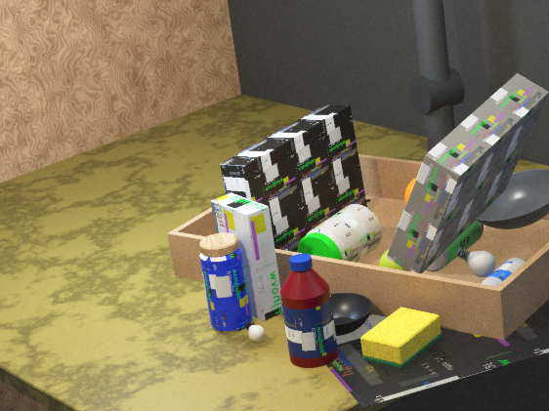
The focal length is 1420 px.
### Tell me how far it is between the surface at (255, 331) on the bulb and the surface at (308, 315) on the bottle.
0.14 meters

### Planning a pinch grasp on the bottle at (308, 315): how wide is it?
0.07 meters

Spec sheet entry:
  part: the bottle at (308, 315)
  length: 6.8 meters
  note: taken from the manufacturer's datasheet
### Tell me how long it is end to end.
It looks closer to 0.16 meters, so I'd double-check that 6.8 meters.

